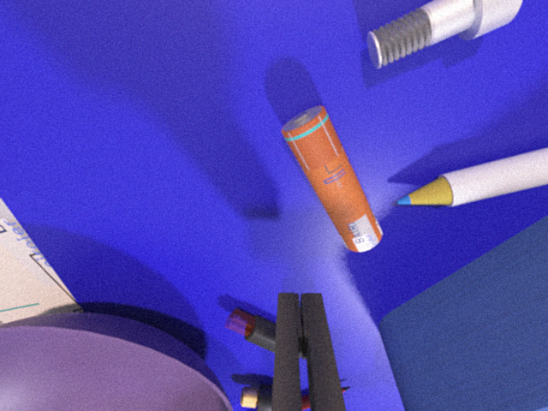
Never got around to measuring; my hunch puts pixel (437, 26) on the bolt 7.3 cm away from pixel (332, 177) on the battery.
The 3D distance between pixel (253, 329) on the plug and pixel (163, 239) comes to 7.8 cm.
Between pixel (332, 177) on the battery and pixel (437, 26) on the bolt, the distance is 5.6 cm.
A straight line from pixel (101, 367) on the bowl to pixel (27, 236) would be 12.3 cm long.
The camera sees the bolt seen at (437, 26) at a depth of 8.3 cm.
